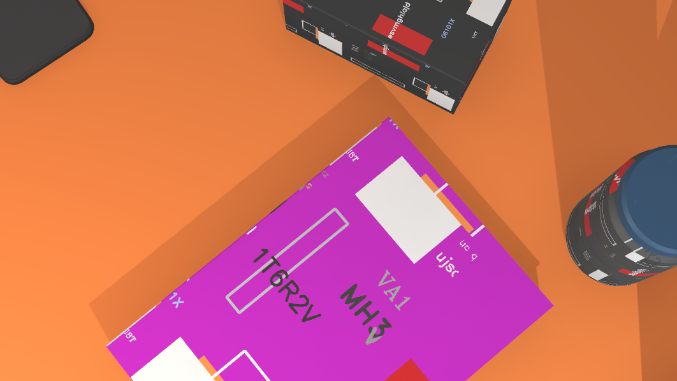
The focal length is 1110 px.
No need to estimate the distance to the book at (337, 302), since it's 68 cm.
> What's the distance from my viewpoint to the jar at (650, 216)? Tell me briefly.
57.7 cm.
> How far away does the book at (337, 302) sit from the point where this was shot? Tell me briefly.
68 cm, going by the figure you gave.
